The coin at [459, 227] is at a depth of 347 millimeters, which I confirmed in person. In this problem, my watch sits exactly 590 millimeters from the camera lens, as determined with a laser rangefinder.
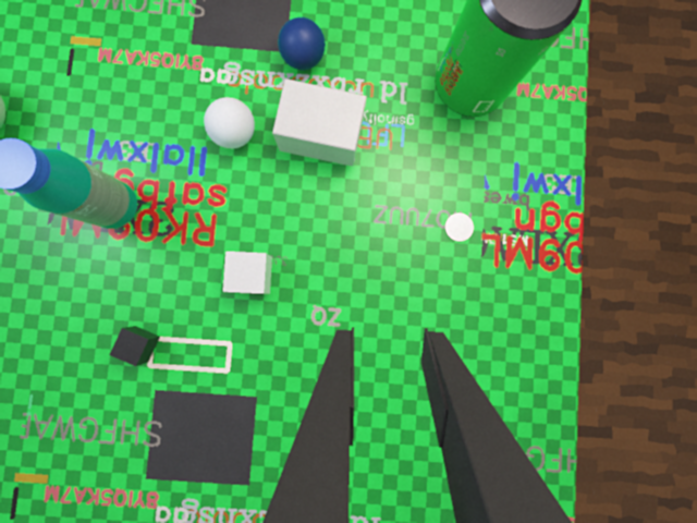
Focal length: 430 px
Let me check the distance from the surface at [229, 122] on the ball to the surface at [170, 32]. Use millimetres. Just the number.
116
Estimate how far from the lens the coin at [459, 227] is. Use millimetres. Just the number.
347
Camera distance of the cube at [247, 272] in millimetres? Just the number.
312
